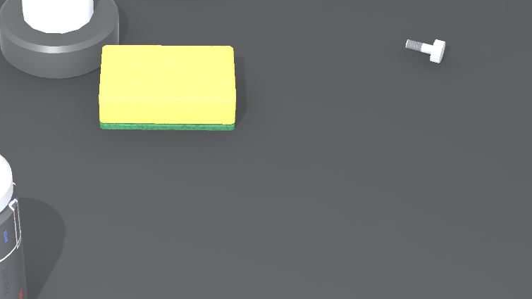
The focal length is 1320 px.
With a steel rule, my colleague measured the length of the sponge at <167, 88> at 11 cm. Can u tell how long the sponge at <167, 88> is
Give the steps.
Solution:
Physical size = 11.0 cm (your figure)
Answer: 11.0 cm
